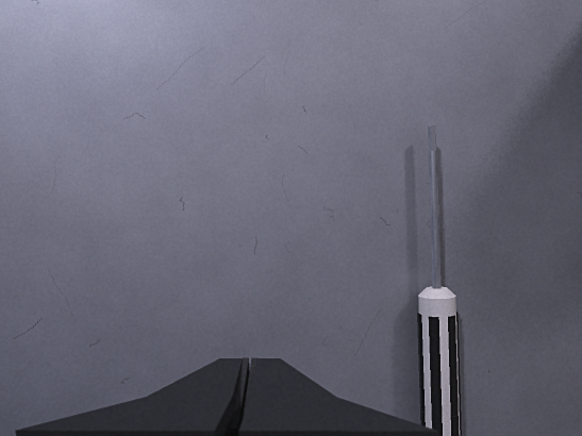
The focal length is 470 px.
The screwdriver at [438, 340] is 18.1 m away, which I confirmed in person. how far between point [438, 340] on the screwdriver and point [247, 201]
9.2 centimeters
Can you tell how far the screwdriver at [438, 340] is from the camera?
About 18.1 centimeters, going by the photo. Is 18.1 m a typo?
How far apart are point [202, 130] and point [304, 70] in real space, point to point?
4.7 centimeters
